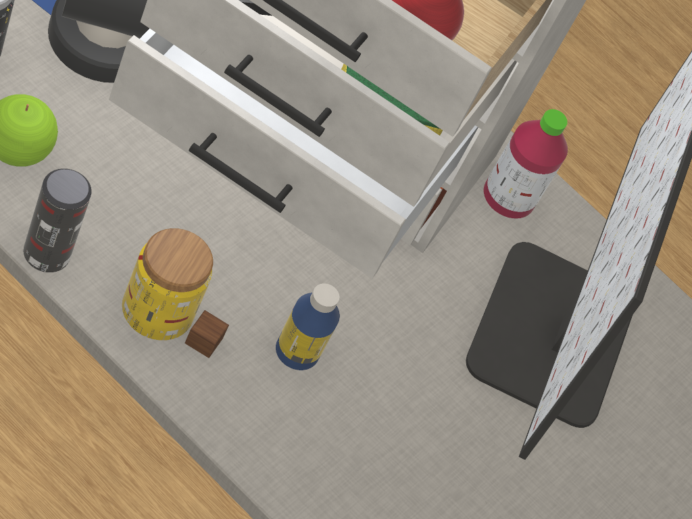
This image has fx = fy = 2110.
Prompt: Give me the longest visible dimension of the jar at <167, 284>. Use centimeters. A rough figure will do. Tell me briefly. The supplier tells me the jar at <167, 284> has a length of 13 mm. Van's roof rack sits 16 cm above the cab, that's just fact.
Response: I think there's been a mix-up: it looks like 13 cm, not 13 mm.

